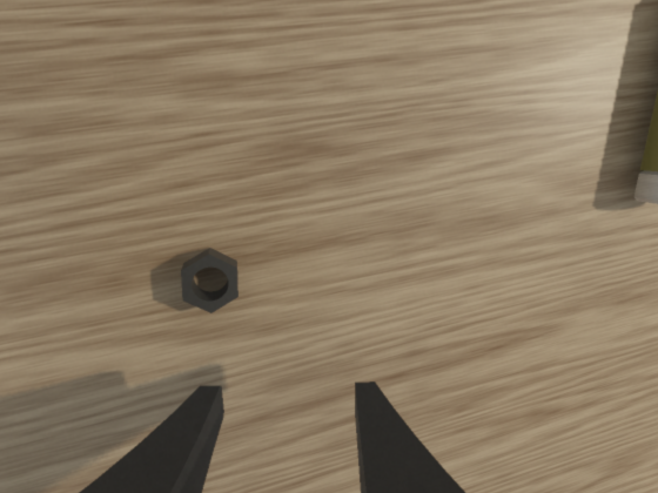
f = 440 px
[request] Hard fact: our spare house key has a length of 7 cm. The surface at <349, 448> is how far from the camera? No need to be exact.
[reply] 13 cm
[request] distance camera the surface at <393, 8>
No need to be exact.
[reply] 11 cm
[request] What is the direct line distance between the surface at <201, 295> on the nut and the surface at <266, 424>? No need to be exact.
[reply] 4 cm
